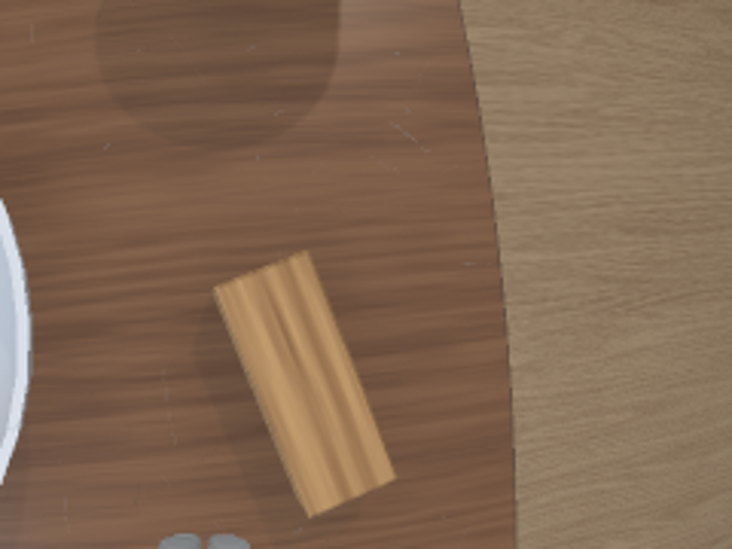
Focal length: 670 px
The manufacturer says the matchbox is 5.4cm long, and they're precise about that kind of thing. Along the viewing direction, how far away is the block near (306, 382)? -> About 19.3cm.
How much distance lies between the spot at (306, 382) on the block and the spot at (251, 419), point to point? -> About 3.4cm.
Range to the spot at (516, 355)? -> About 123.7cm.
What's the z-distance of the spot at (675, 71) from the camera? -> About 139.8cm.
